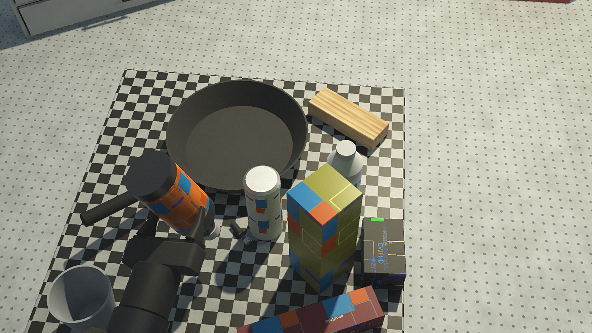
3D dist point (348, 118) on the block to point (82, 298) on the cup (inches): 20.3
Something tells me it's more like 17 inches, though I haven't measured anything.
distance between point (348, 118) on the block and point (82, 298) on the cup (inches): 20.3
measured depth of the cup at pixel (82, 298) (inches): 34.6
